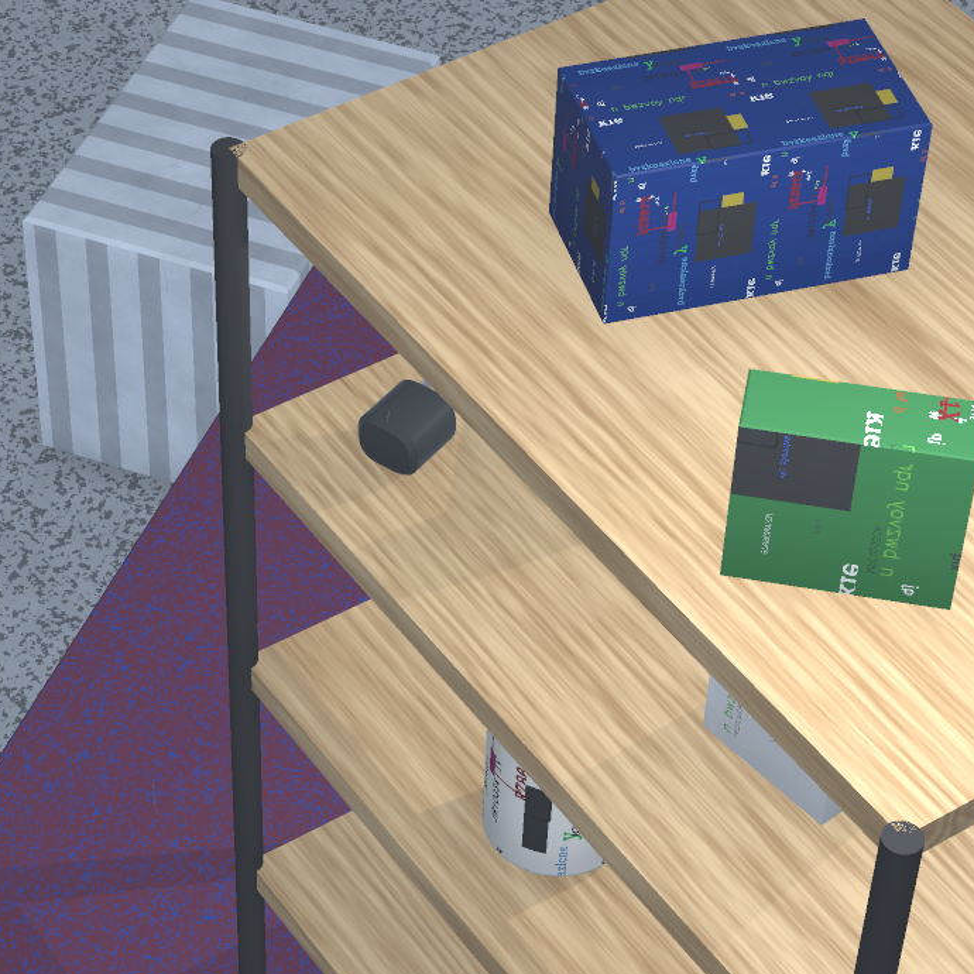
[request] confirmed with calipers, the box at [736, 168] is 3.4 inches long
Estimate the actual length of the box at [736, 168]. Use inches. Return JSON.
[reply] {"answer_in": 3.4}
